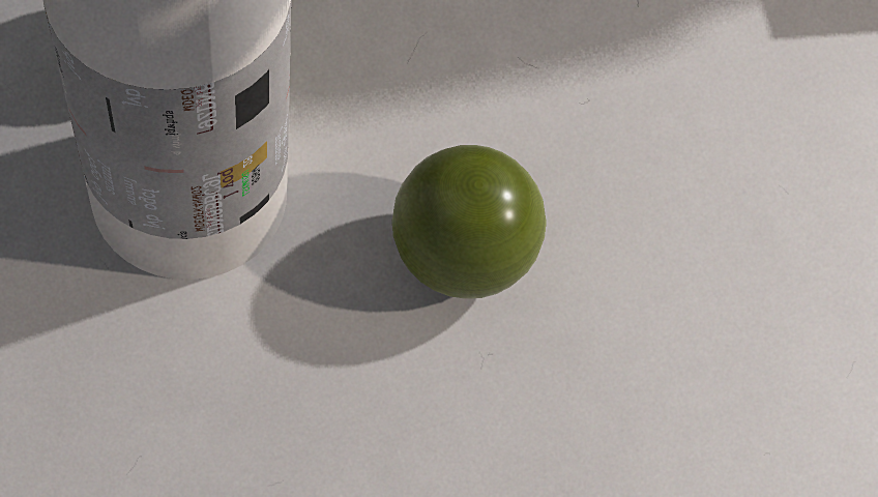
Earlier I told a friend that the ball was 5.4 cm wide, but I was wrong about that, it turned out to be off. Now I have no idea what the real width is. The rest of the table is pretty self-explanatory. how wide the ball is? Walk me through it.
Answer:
Distance from the camera ≈ 61.5 cm
Endpoints: (414, 275), (522, 168)
Span in pixels = √((522 - 414)² + (275 - 168)²) = 152 px
Focal length ≈ 1450 px
True span = distance from the camera · span in pixels / focal length = 61.5 · 152 / 1450 = 6.4 cm
